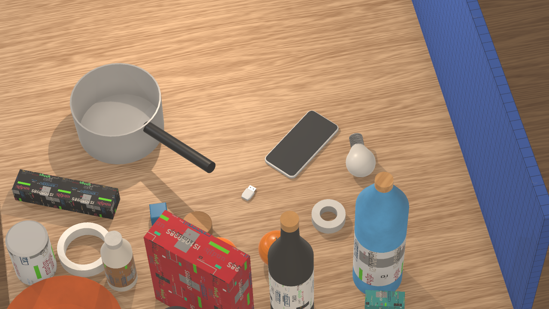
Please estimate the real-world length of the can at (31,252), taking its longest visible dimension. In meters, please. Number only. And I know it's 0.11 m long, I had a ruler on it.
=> 0.11
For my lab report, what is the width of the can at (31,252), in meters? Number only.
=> 0.07
